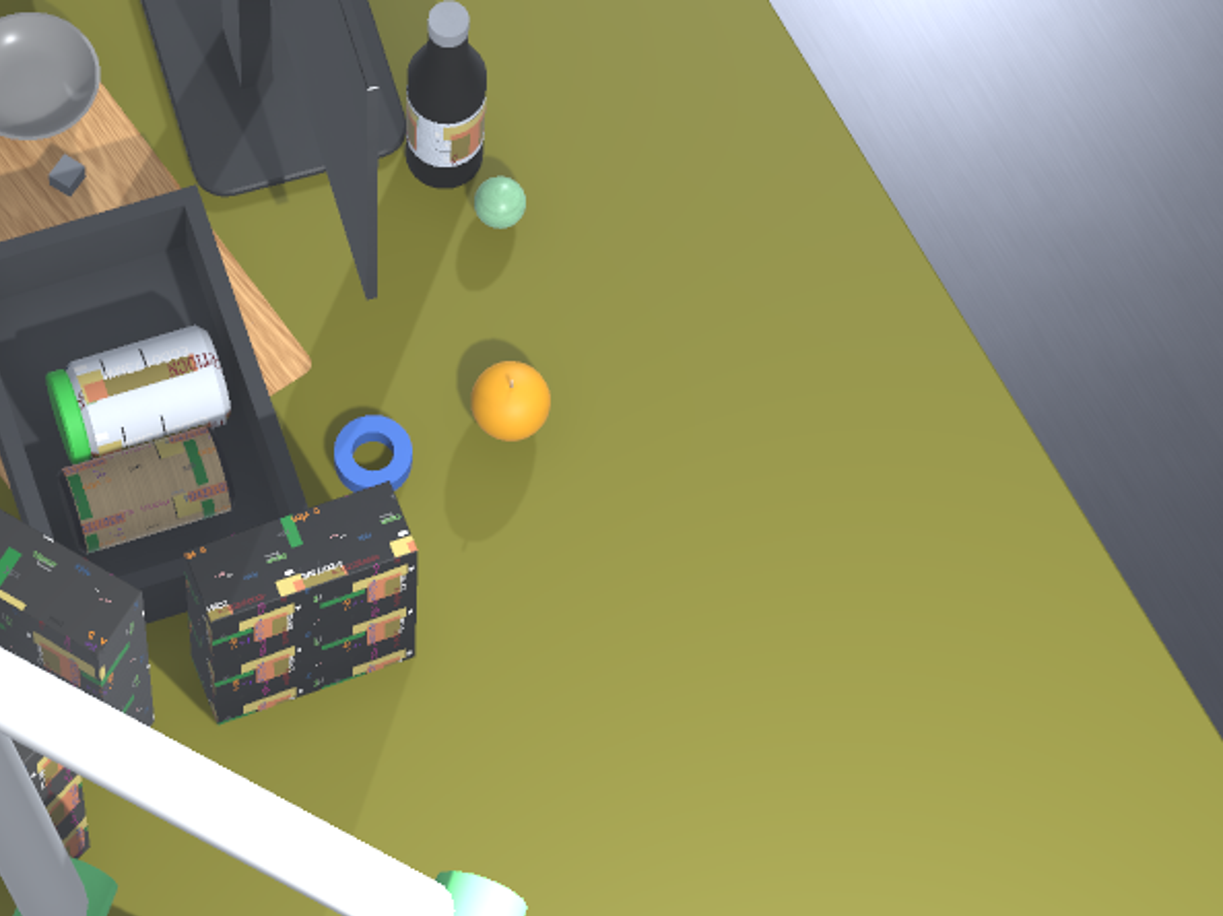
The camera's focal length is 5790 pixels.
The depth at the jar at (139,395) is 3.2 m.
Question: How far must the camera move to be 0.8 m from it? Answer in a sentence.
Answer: Going by the figure you gave, it's 2.4 m.

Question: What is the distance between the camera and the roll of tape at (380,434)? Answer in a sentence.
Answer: The depth is 3.2 m.

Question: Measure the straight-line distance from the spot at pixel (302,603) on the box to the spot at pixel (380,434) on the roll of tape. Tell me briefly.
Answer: 0.2 m

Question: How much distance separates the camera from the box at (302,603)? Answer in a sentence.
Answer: The camera is 3.1 m from the box at (302,603).

